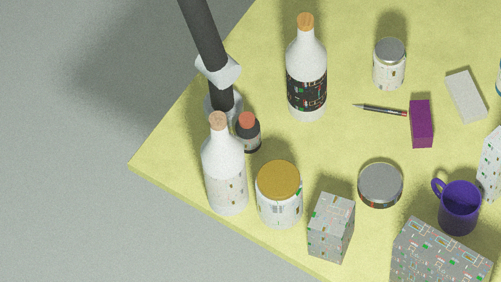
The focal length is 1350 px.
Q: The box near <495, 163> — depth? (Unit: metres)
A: 2.38 m.
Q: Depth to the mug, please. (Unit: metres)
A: 2.51 m.
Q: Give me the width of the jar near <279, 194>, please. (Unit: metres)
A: 0.08 m.
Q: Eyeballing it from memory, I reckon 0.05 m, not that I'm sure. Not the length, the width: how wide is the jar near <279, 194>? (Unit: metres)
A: 0.08 m.
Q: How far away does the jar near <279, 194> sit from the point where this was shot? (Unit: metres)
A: 2.37 m.
